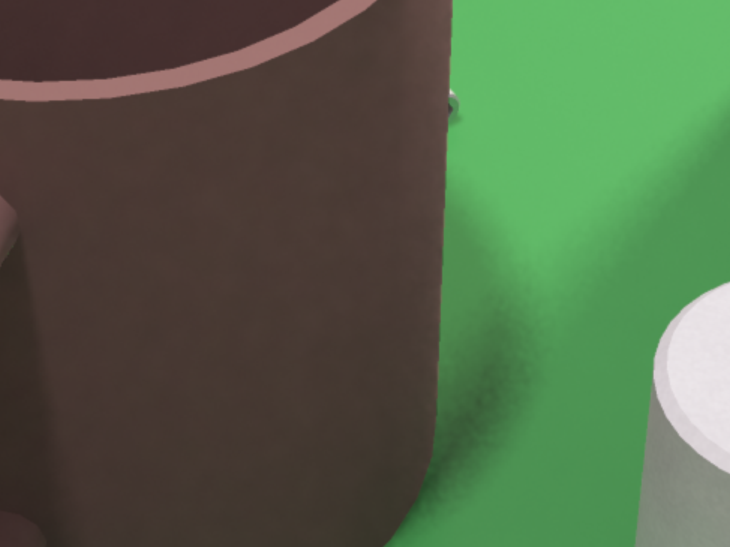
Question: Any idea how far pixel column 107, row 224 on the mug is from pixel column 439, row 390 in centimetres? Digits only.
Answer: 9.2

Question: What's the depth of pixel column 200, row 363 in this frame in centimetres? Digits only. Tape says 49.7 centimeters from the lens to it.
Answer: 49.7

